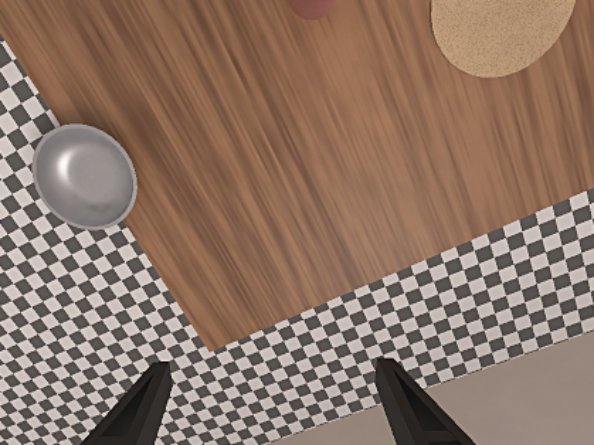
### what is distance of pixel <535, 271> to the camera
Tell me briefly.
Depth: 35.6 cm.

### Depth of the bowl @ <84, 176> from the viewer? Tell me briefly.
Roughly 31.8 cm.

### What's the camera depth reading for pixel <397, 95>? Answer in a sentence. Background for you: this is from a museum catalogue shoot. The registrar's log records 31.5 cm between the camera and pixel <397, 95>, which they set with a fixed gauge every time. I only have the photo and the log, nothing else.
It's 31.5 cm.

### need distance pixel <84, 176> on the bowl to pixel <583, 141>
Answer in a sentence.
I get 39.3 cm.

